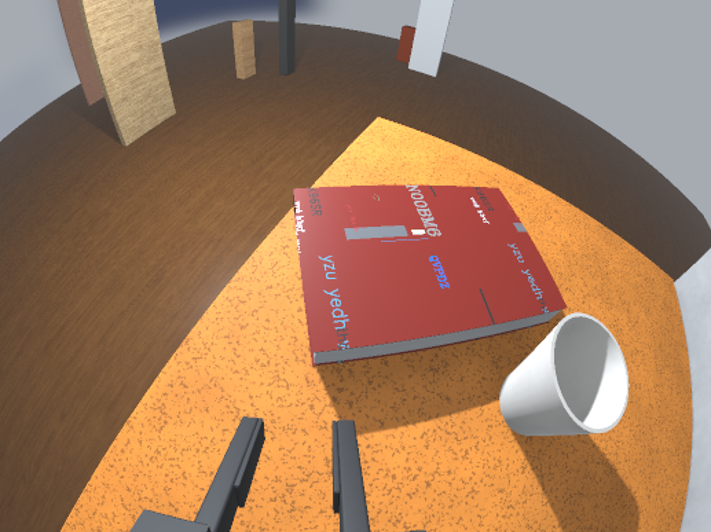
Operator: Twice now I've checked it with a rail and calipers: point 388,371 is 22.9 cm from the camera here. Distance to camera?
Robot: The answer is 22.9 cm.
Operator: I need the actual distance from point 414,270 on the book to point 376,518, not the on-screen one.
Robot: Straight line: 19.2 cm.
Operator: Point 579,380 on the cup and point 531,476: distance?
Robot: 8.8 cm
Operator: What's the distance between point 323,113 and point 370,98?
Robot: It comes to 46.8 cm.
